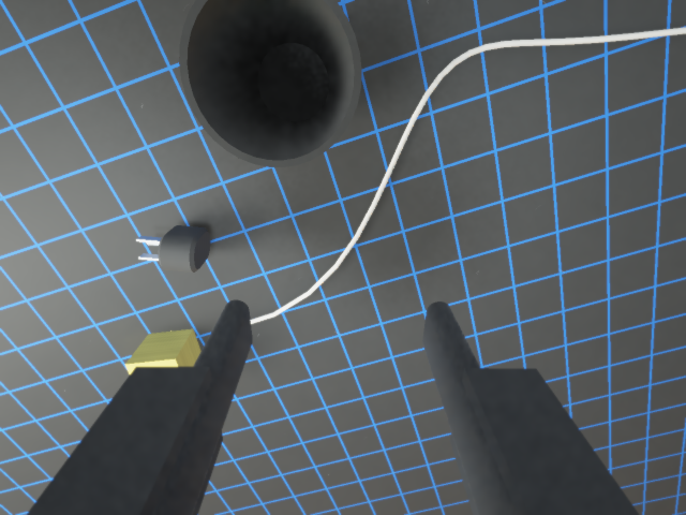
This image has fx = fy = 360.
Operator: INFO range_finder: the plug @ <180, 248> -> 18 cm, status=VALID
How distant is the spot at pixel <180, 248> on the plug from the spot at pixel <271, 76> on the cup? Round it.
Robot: Approx. 10 cm.
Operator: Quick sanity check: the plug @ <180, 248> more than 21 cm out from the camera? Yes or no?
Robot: No.
